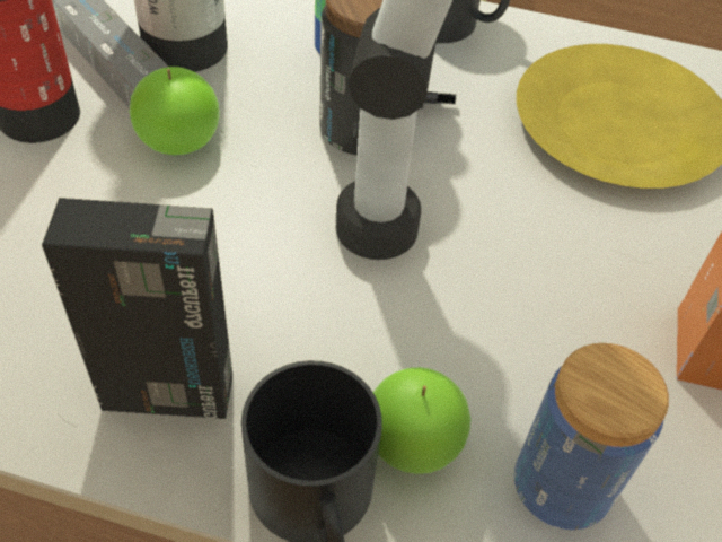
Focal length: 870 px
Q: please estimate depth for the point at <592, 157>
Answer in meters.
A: 0.819
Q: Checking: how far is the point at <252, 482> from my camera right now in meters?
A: 0.551
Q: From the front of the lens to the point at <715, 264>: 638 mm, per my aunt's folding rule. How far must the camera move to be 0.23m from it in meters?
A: 0.408
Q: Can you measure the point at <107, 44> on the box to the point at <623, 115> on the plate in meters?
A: 0.512
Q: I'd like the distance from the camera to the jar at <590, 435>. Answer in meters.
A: 0.498
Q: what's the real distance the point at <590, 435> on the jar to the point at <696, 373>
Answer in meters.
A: 0.206
